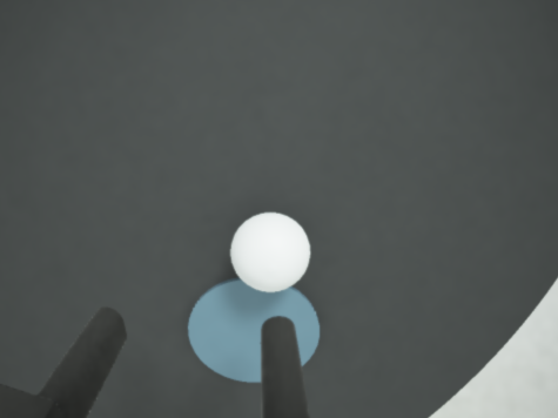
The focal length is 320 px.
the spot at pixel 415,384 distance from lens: 23.5 cm.
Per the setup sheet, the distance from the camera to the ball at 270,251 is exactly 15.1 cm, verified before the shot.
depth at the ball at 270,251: 15.1 cm.
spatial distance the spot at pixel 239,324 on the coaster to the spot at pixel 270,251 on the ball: 8.1 cm.
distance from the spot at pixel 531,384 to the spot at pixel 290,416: 222.4 cm.
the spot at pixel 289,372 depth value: 8.8 cm.
